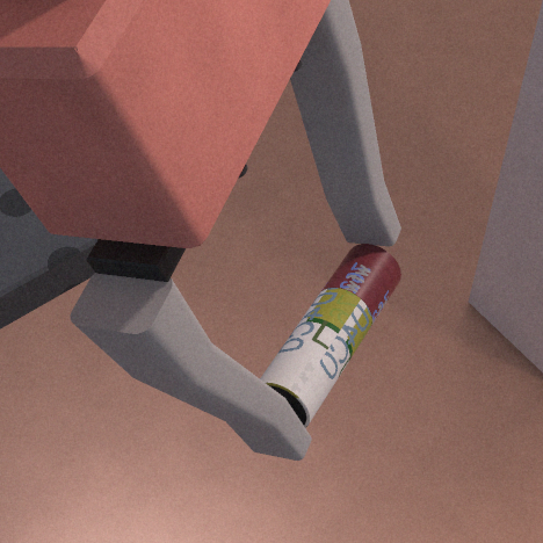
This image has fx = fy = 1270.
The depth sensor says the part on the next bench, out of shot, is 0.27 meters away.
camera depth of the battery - 0.361 meters
